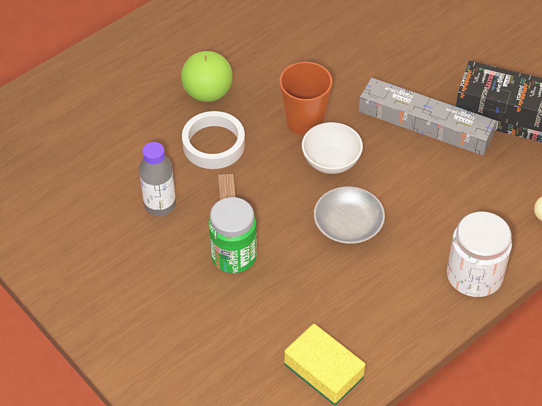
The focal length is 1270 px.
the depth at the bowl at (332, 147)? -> around 1.93 m
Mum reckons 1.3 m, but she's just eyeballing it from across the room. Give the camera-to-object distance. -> around 1.93 m
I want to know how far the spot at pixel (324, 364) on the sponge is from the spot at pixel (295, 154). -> around 0.39 m
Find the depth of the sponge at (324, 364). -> around 1.67 m
